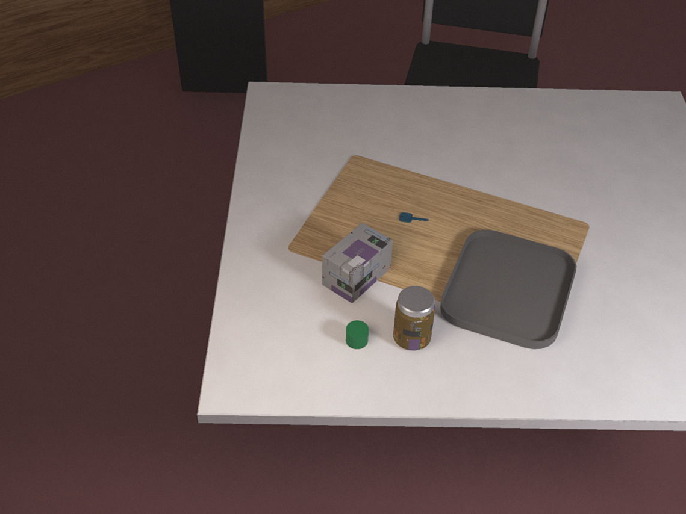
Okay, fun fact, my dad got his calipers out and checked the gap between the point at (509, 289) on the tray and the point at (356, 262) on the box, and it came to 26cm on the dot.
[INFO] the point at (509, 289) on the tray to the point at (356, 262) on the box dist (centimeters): 26
